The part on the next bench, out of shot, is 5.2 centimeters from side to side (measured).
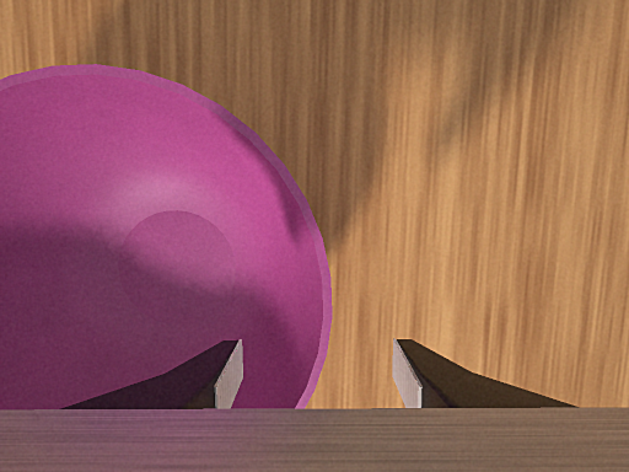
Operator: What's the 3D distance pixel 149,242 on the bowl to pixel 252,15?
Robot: 12.5 centimeters.
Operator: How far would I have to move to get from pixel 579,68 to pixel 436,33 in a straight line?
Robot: 7.5 centimeters.
